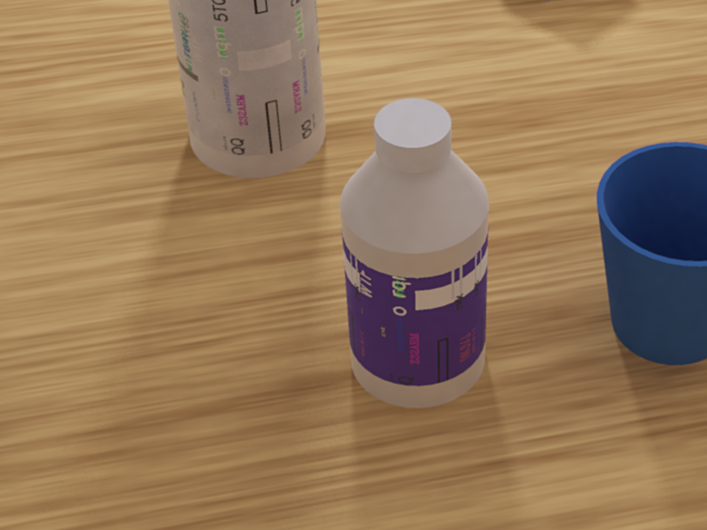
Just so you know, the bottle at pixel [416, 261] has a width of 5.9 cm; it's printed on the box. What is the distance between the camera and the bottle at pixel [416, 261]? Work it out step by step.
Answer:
Physical size = 5.9 cm (your figure)
Edges: (343, 253), (487, 253)
Size in pixels = 487 - 343 = 144 px
Focal length ~ 1560 px
Distance from the camera = focal length * physical size / size in pixels = 1560 * 5.9 / 144 = 63.9 cm
